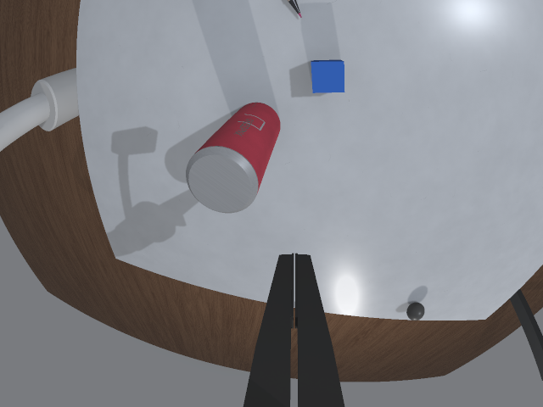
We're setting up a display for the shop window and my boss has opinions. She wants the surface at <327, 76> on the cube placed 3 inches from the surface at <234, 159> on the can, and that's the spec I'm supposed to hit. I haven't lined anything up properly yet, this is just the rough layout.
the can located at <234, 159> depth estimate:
6.1 inches
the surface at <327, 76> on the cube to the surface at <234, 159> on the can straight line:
5 inches
